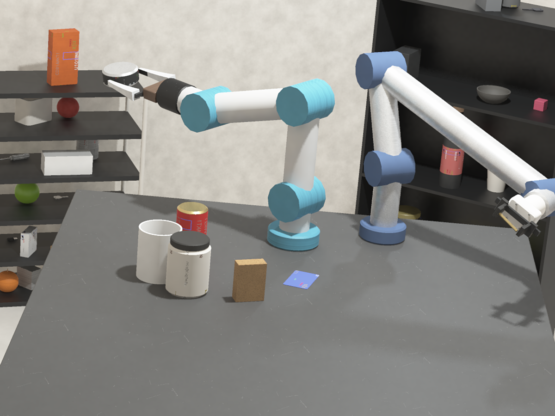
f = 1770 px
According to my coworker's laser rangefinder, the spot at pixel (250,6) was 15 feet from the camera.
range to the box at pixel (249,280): 9 feet
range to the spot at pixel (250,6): 15 feet
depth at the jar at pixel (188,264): 9 feet
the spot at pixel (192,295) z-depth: 9 feet
